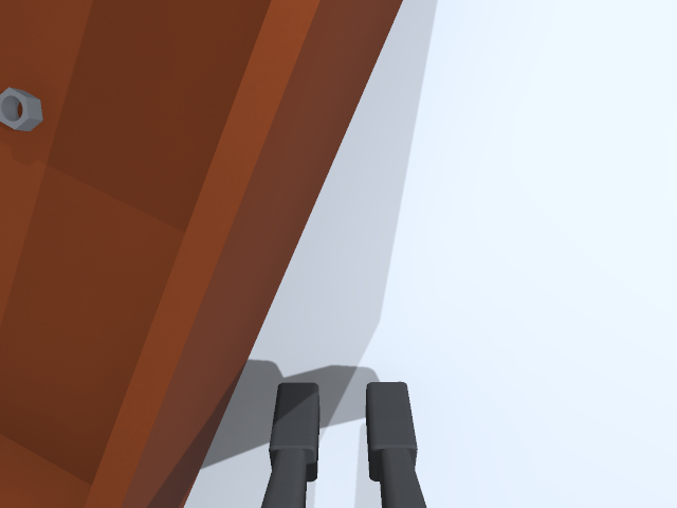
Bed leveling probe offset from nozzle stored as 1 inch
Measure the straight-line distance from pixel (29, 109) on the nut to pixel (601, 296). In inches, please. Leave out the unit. 6.2
